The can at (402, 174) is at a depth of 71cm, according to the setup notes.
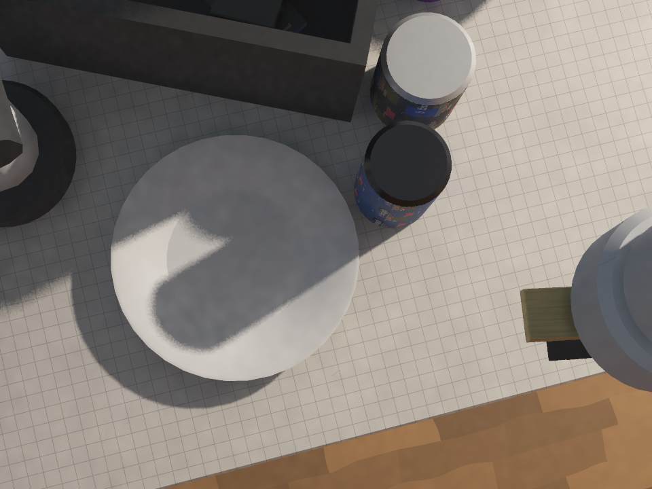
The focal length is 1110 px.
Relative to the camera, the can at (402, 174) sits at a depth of 71cm.
